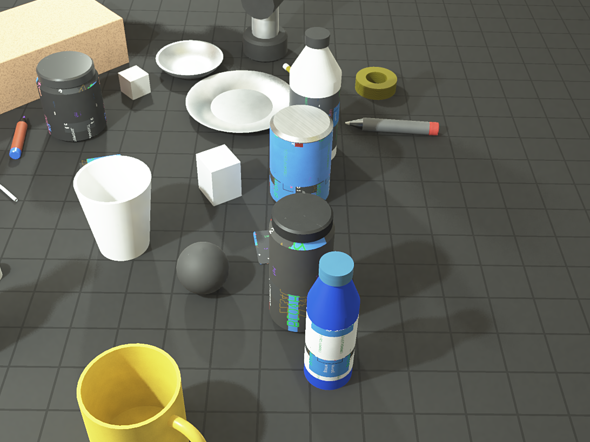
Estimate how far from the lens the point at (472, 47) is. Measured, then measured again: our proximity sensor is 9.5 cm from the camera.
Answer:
The range from the camera to the point at (472, 47) is 123.4 cm.
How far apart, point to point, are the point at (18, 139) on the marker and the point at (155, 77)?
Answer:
The direct distance between the point at (18, 139) on the marker and the point at (155, 77) works out to 23.7 cm.
